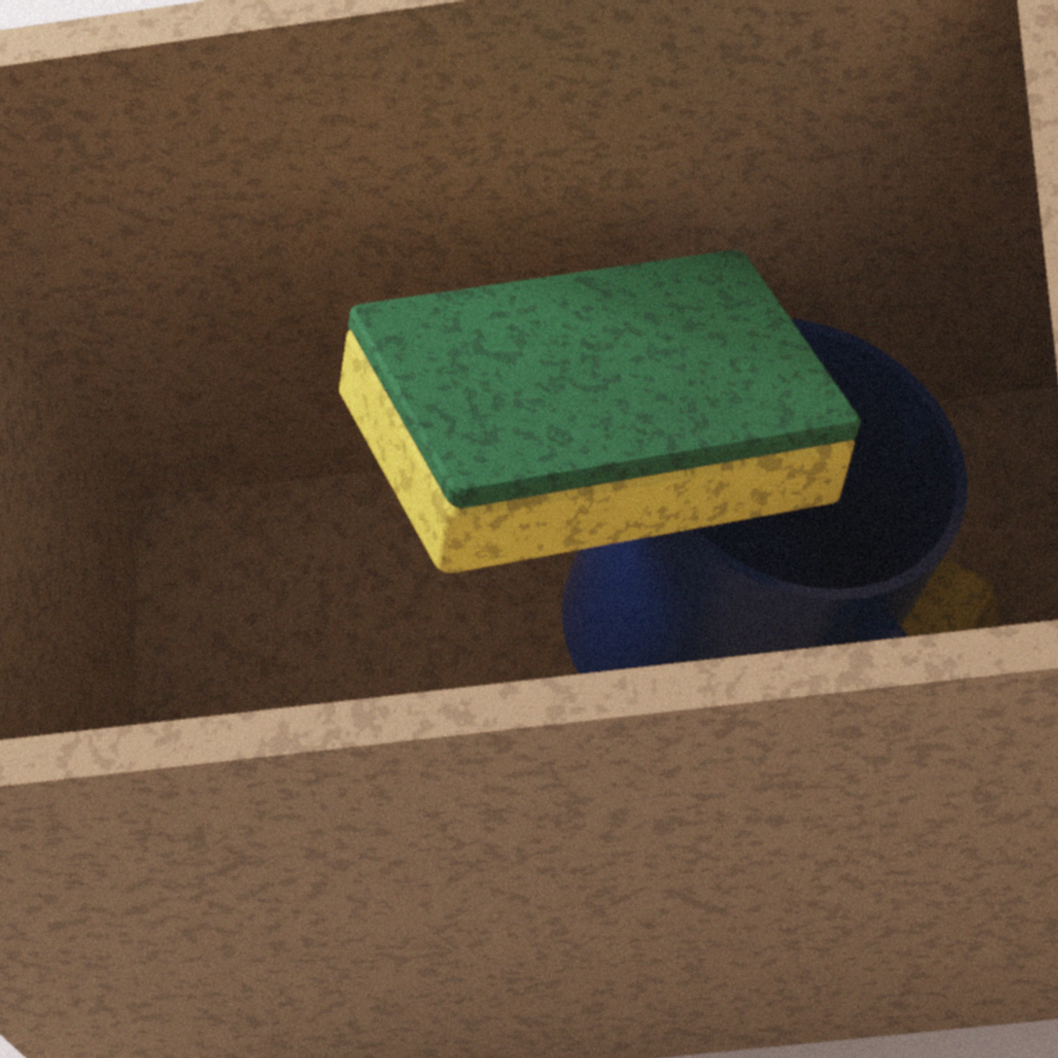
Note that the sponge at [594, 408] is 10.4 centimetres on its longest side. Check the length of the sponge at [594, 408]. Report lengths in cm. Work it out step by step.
Actual span = 10.4 cm (your figure)
So the length is 10.4 cm.
